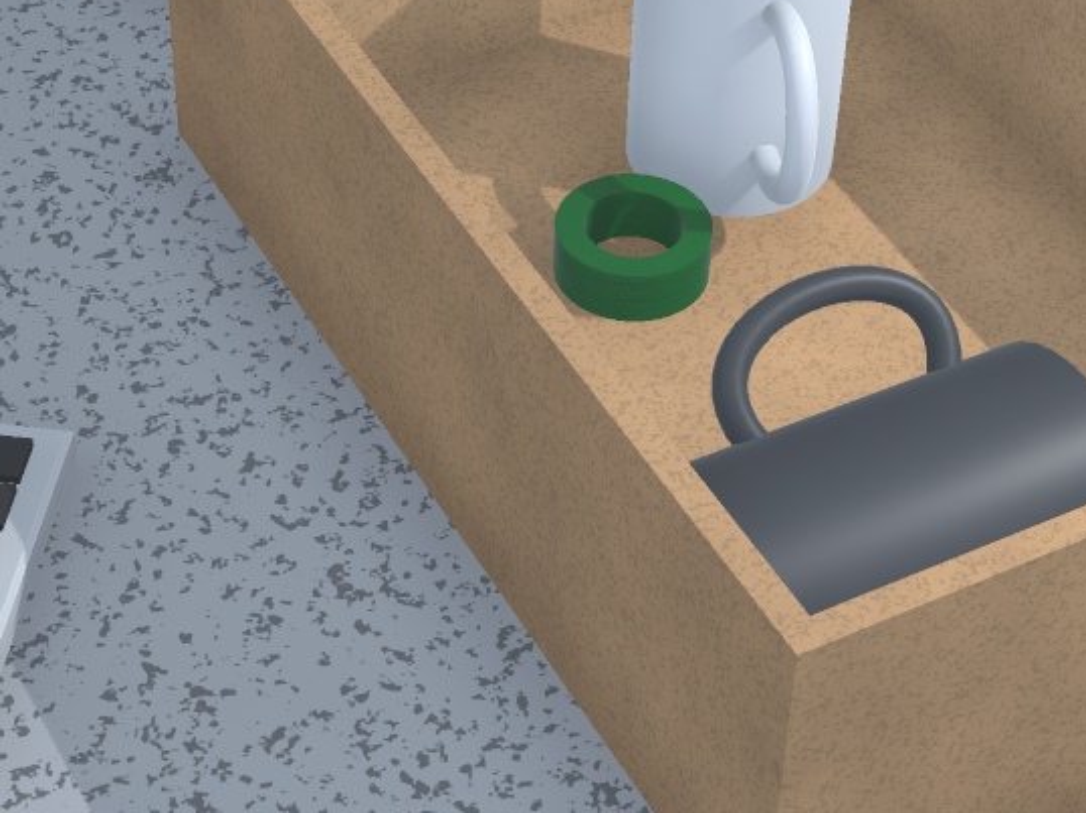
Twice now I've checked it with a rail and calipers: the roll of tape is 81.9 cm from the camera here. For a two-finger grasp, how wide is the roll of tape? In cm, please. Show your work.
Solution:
Depth = 81.9 cm, as given
Opposite edges: (554, 247), (709, 247)
Apparent size = 709 - 554 = 155 px
Focal length: about 2980 px
True size = depth * apparent size / focal length = 81.9 * 155 / 2980 = 4.3 cm
